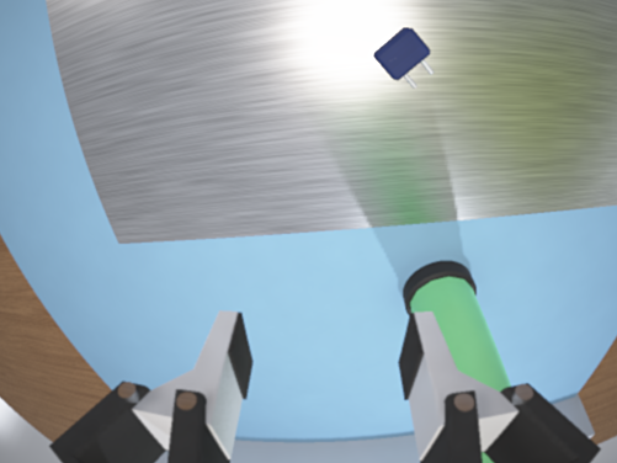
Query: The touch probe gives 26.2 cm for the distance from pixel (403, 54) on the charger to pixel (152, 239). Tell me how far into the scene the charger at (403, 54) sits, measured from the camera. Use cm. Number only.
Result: 18.9
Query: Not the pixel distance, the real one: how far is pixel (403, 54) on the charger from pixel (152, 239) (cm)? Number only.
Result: 26.2
